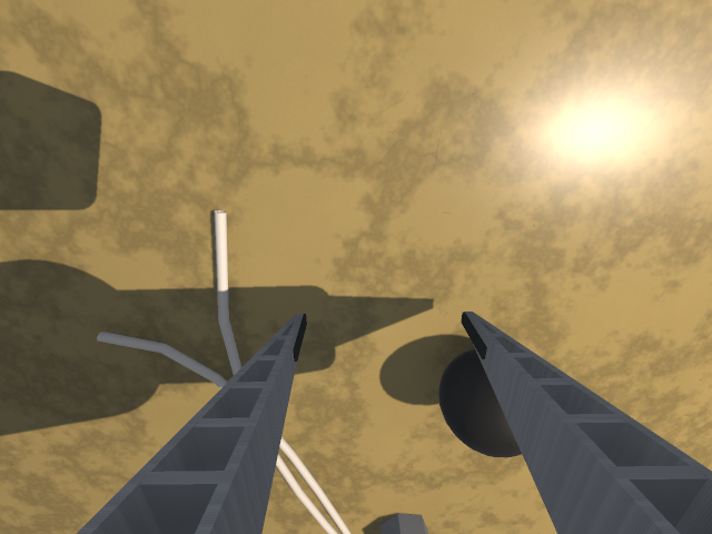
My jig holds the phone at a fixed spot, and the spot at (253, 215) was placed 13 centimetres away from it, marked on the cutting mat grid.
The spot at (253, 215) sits 13 centimetres from the camera.
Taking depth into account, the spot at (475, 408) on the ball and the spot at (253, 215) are 12.3 centimetres apart.
